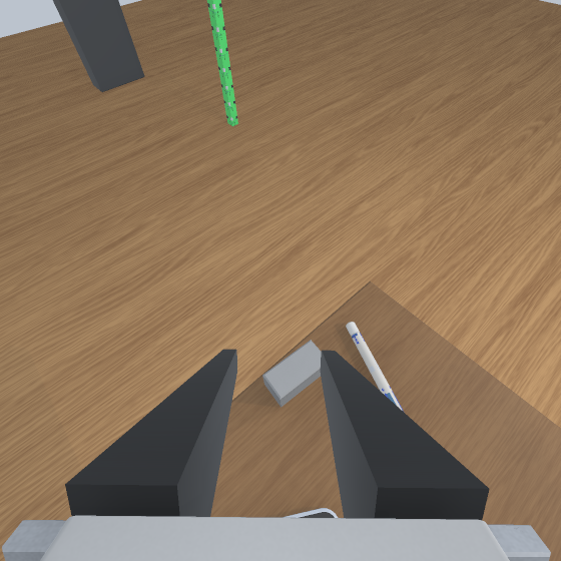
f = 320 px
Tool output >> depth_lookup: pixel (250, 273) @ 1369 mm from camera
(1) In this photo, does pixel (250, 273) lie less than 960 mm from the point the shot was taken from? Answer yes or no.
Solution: no
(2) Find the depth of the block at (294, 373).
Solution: about 262 mm
